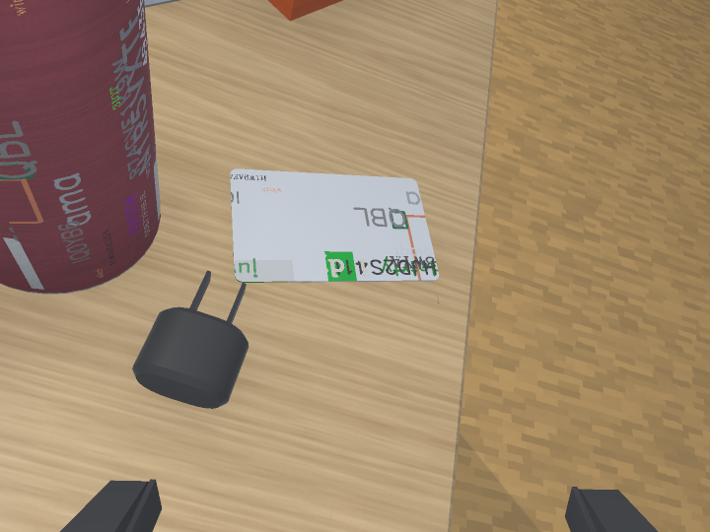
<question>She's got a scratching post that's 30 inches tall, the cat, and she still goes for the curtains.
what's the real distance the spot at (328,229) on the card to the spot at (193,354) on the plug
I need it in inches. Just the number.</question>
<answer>3.4</answer>
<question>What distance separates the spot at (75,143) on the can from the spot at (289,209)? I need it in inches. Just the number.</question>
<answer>4.1</answer>
